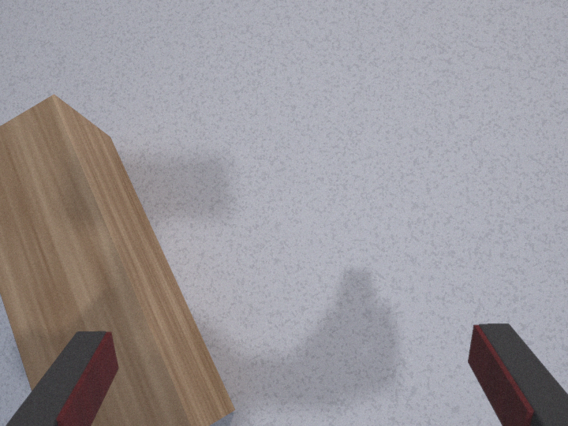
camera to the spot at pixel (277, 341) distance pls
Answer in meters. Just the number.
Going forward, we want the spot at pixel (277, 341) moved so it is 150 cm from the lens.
0.2
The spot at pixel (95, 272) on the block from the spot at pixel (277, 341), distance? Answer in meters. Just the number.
0.081
